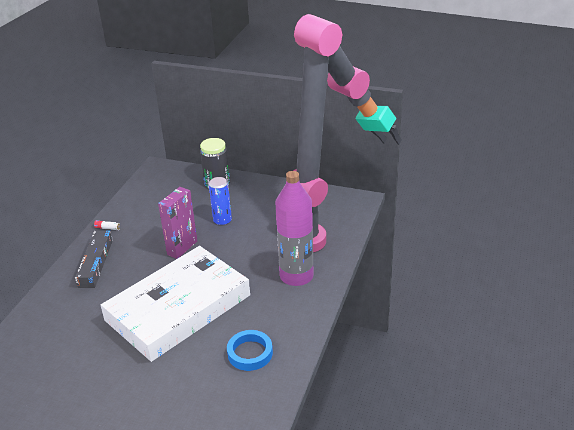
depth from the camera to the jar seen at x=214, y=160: About 2.17 metres
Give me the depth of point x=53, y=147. About 3.84 metres
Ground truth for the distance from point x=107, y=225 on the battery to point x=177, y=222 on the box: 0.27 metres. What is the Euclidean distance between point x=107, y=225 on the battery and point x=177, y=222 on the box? 0.27 metres
